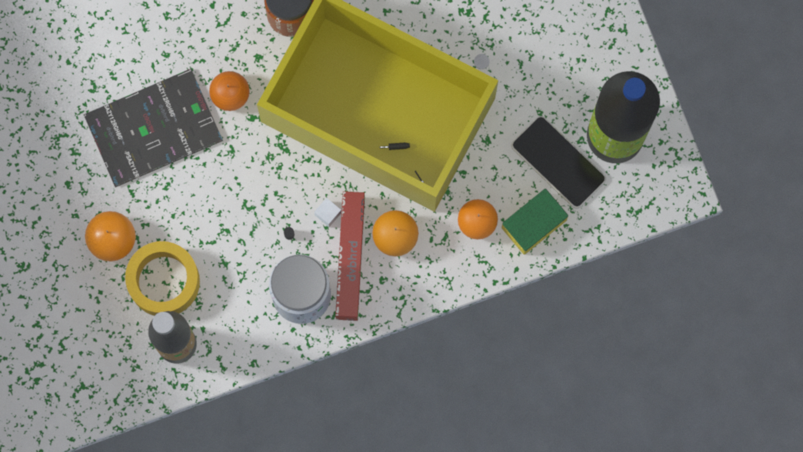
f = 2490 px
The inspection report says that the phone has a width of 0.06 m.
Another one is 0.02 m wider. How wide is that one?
0.08 m

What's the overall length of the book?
0.15 m

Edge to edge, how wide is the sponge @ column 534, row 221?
0.05 m

